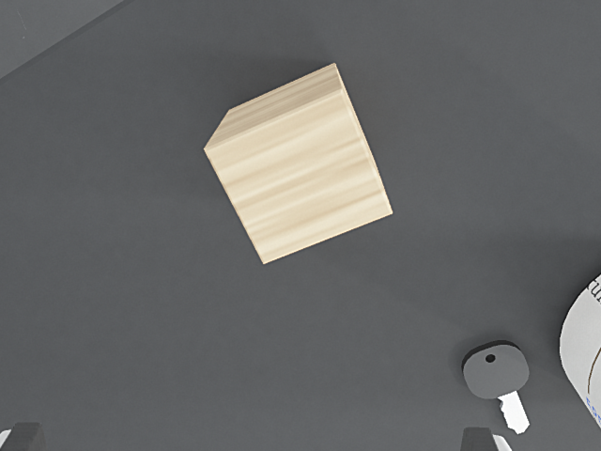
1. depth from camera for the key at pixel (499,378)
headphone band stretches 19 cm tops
23 cm
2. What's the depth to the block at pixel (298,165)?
14.8 cm
